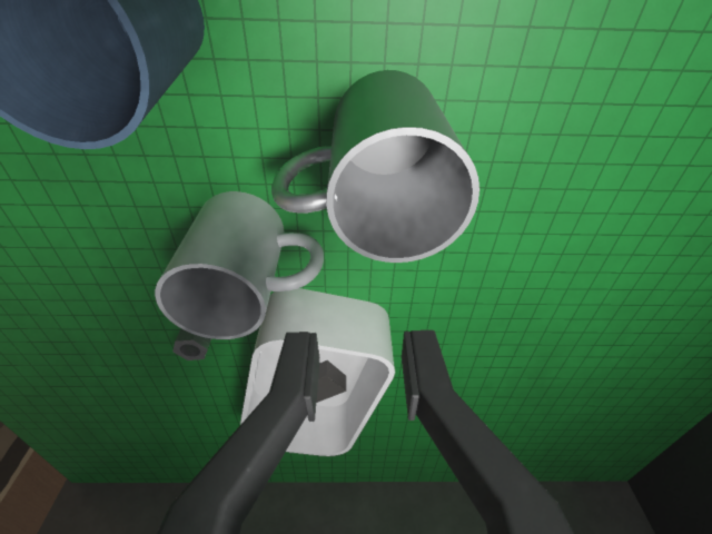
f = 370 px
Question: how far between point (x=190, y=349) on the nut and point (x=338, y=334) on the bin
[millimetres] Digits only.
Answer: 179

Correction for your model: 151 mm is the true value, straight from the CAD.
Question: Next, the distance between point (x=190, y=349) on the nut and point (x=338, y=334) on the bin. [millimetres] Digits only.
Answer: 151

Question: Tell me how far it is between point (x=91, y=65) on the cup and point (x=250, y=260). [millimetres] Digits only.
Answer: 110

